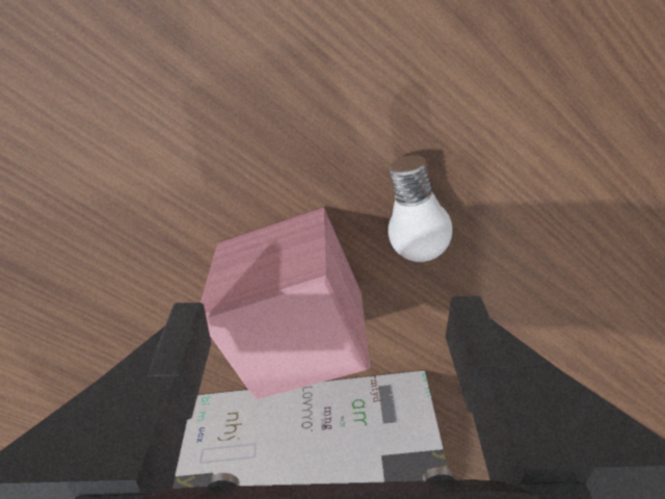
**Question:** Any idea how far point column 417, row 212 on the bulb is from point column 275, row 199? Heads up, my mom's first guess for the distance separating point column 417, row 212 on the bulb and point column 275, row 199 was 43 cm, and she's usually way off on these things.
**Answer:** 4.9 cm

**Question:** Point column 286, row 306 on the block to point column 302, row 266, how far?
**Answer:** 1.3 cm

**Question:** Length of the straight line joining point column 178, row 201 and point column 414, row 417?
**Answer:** 12.5 cm

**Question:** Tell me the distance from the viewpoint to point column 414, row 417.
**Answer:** 20.2 cm

